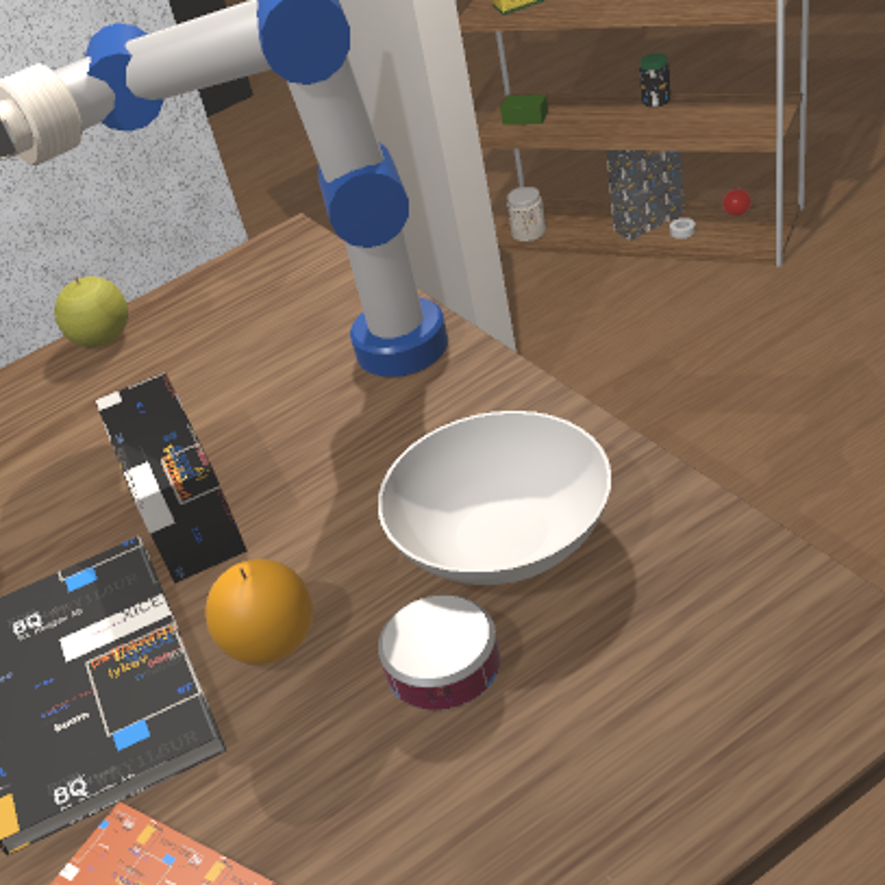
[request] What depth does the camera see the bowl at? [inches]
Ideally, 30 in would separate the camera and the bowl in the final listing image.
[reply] About 38.9 in.
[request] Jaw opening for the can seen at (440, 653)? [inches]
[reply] Looks like 3.2 in.
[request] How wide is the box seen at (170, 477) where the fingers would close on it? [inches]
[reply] Probably around 2.5 in.
